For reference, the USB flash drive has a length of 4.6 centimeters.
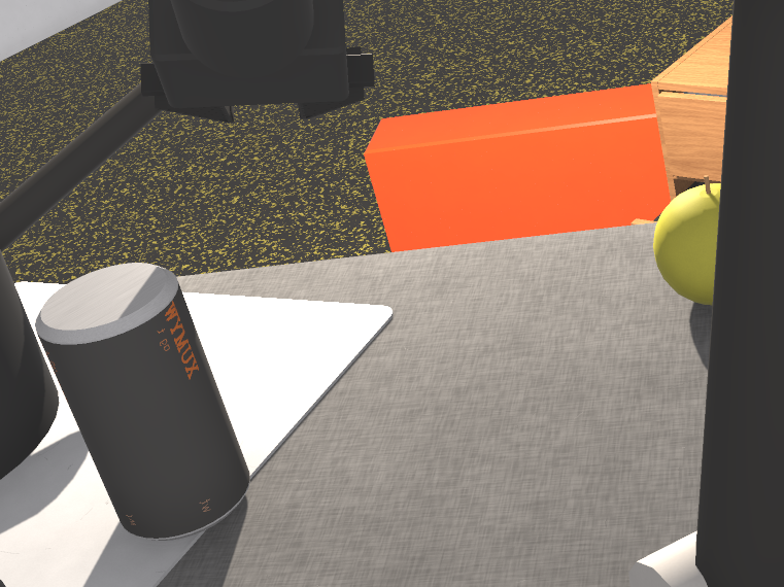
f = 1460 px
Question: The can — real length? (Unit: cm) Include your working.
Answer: Depth ≈ 69.2 cm
Edges: (92, 271), (203, 531)
Size in the image = √((203 - 92)² + (531 - 271)²) = 283 px
Actual size = depth × size in the image / focal length = 69.2 × 283 / 1460 = 13.4 cm
